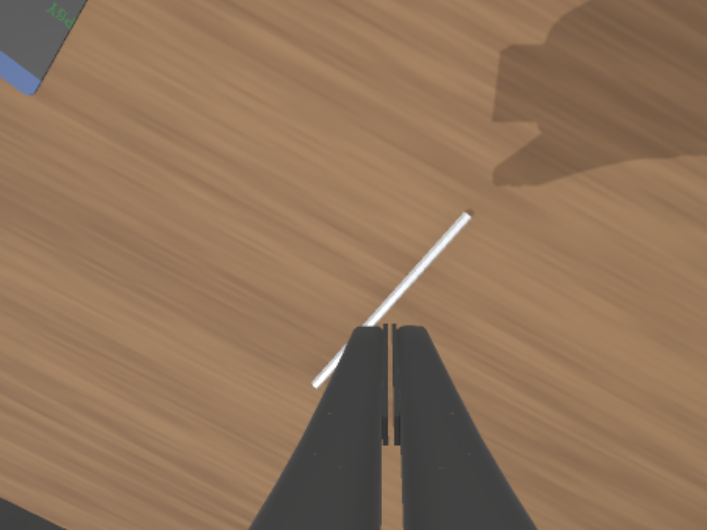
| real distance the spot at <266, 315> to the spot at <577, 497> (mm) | 138 |
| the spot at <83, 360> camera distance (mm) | 198 |
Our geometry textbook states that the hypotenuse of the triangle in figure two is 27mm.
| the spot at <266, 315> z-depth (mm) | 187 |
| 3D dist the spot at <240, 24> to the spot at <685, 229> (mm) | 162 |
